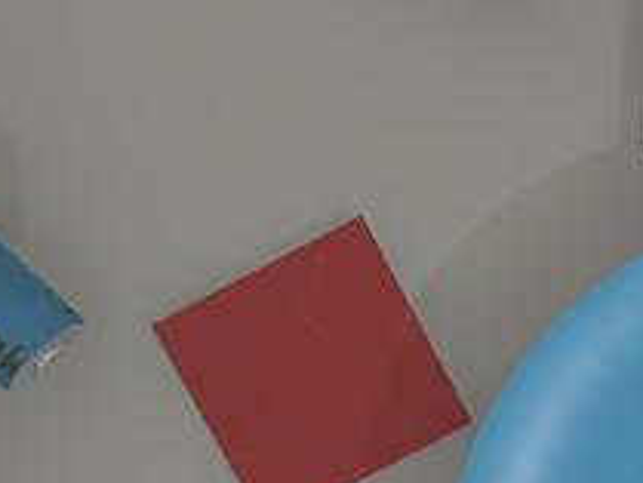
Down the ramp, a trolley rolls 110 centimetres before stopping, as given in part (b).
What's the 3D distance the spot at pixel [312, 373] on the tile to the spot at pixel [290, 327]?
1.1 centimetres.
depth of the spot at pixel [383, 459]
23.3 centimetres.
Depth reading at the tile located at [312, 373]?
23.5 centimetres.
